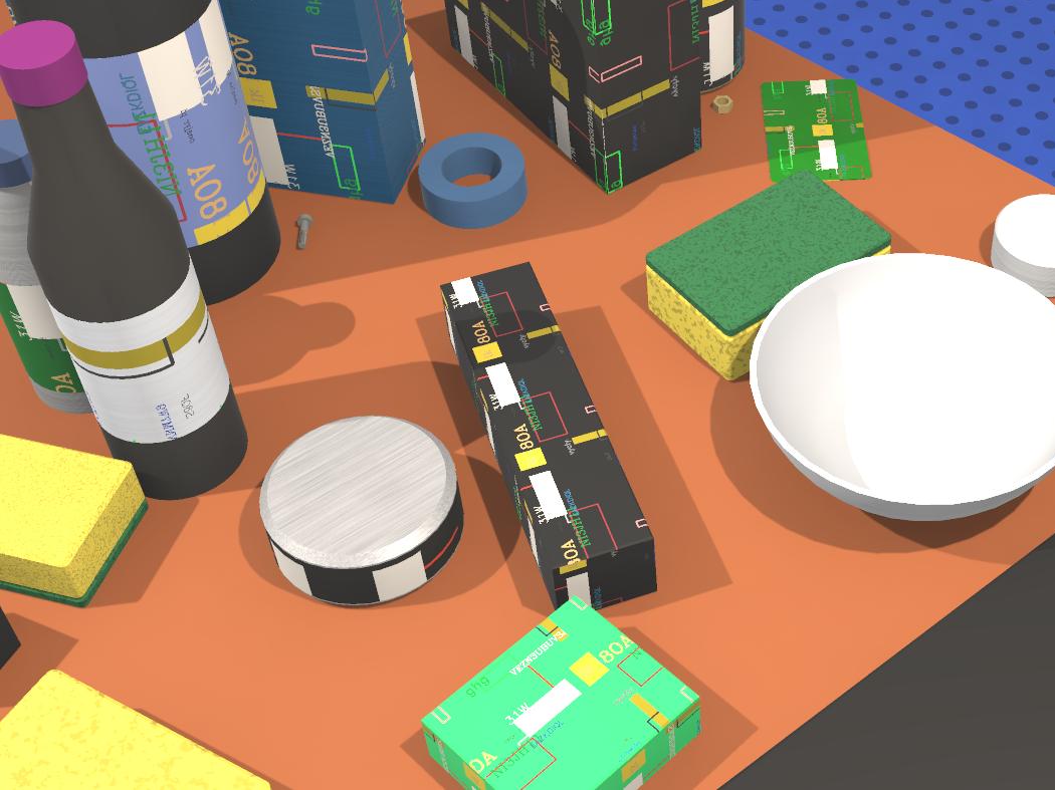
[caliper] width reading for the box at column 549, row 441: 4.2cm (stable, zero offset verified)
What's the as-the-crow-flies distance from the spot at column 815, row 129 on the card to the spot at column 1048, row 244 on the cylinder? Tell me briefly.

Straight line: 13.9cm.

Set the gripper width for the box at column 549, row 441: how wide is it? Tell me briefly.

4.2cm

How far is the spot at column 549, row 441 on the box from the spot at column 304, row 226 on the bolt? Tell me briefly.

19.7cm

